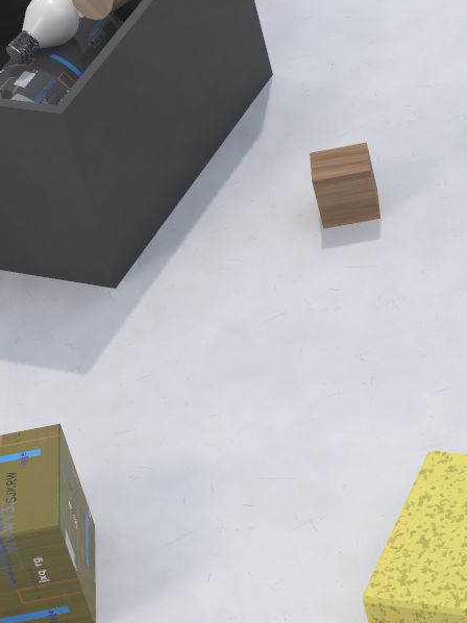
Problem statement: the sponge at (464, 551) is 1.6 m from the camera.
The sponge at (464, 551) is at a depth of 1.6 m.
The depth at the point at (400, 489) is 1.7 m.
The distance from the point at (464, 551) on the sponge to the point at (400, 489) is 0.11 m.
